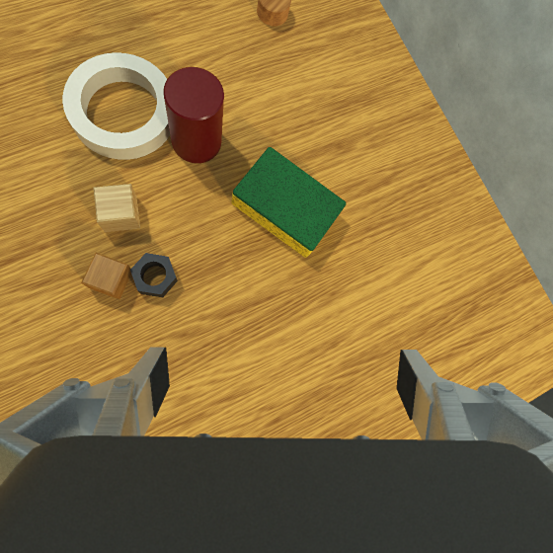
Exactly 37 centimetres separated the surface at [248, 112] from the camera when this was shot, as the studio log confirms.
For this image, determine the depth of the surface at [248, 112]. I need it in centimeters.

The answer is 37 centimetres.

